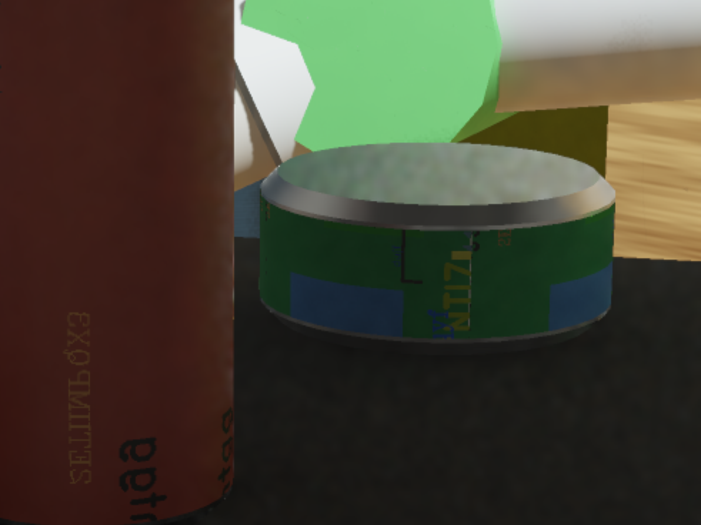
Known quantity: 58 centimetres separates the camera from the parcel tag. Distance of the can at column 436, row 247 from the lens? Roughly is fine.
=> About 53 centimetres
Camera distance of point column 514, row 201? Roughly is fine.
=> About 54 centimetres
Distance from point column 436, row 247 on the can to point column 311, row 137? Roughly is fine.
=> About 35 centimetres
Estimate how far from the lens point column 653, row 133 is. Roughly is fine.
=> About 117 centimetres
